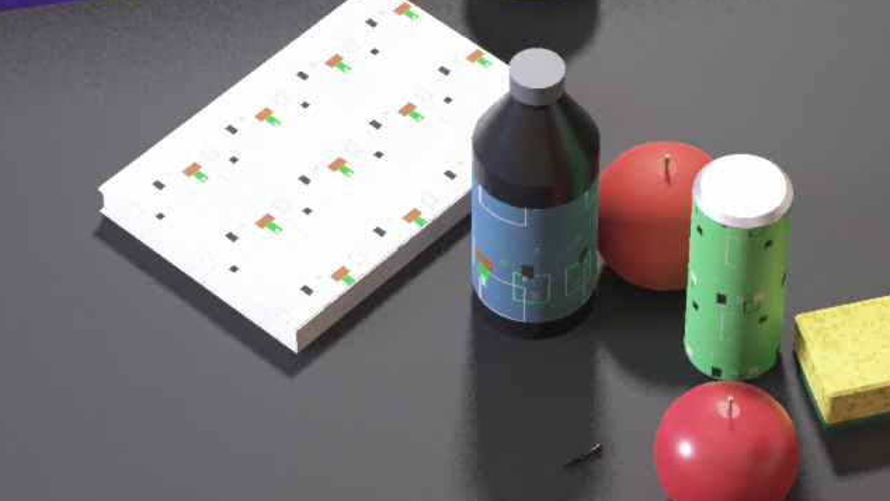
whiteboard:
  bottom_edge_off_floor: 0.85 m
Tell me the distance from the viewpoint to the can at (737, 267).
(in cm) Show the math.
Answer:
Real size ~ 5.2 cm
Edge pixels: (690, 265), (786, 270)
Apparent size = sqrt((786 - 690)**2 + (270 - 265)**2) = 96 px
Focal length ~ 3810 px
Distance from the camera = focal length * real size / apparent size = 3810 * 5.2 / 96 = 206.4 cm
